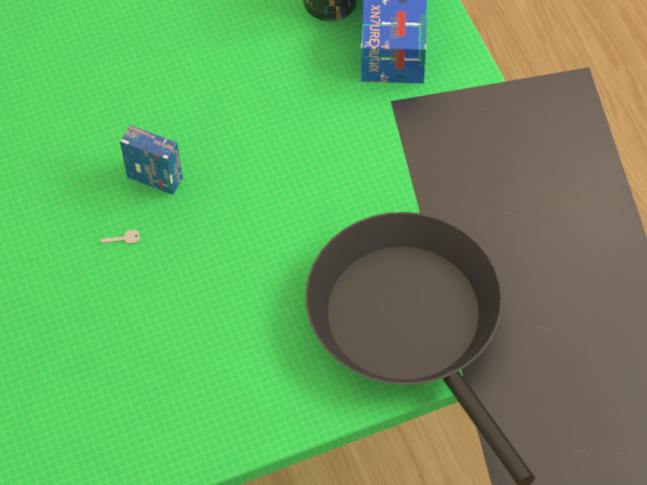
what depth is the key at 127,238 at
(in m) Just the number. 2.25
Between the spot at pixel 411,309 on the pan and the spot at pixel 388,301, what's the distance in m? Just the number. 0.03
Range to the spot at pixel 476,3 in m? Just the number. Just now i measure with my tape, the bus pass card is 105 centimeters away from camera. 3.19
